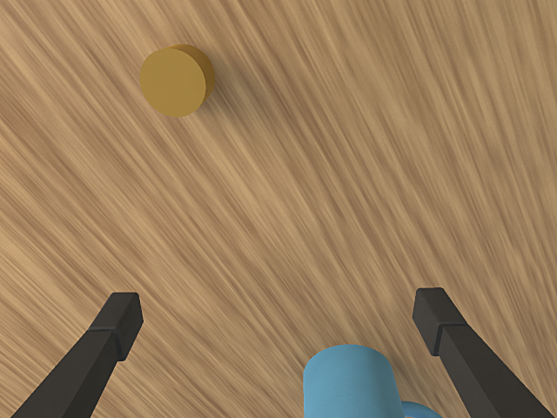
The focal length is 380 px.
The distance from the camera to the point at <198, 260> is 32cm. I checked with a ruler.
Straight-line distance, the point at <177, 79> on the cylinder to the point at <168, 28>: 4.1cm.
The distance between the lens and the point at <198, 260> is 32cm.
